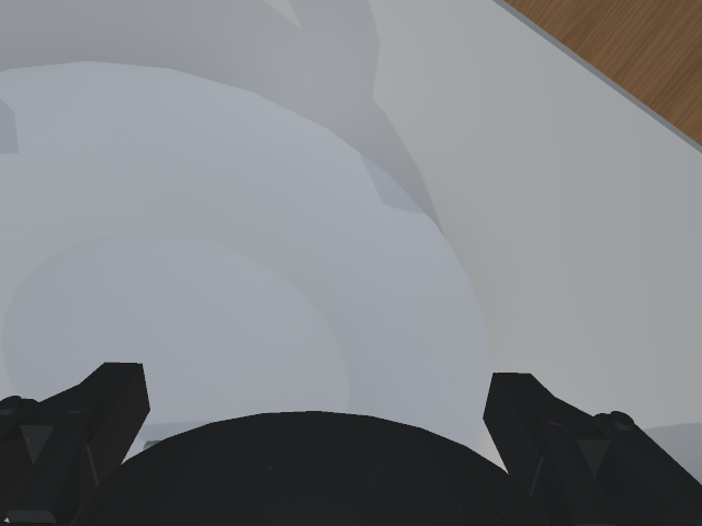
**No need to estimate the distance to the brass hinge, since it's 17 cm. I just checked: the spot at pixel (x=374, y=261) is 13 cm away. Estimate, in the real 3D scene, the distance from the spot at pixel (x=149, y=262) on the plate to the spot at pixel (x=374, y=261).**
7.5 cm

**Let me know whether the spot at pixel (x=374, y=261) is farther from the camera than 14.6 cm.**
No

